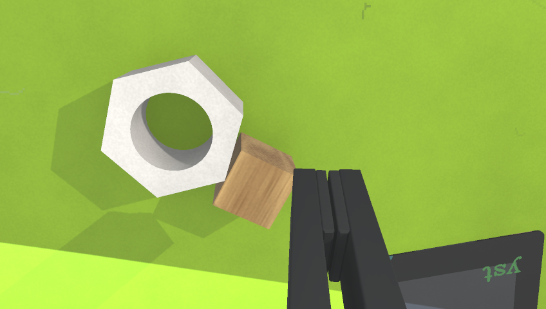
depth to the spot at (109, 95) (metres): 0.135
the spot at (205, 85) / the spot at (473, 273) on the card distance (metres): 0.139
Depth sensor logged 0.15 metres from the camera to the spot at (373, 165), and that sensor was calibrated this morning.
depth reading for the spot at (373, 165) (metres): 0.15
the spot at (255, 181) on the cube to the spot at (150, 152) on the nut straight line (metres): 0.036
